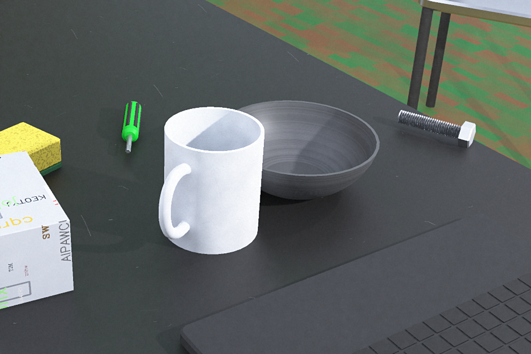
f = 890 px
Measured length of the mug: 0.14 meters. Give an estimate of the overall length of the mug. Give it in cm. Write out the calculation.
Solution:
Physical size ~ 14.0 cm (from the question)
There's nothing to calculate: the length is 14.0 cm.
